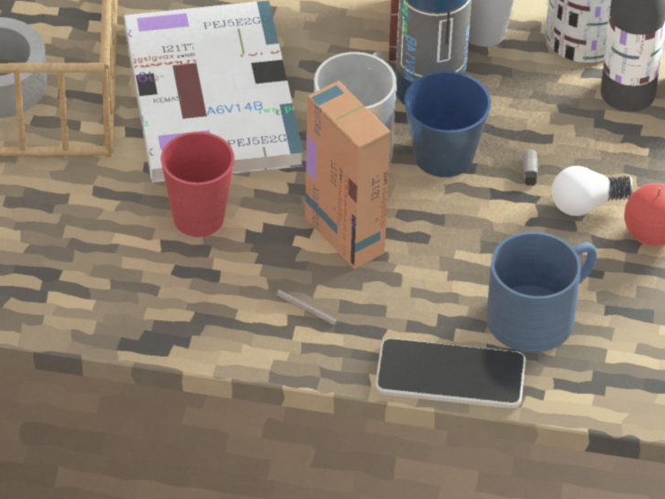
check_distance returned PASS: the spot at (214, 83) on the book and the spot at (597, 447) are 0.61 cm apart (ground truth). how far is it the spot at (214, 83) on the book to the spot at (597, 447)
0.61 cm can't be right. It looks like about 0.61 m.

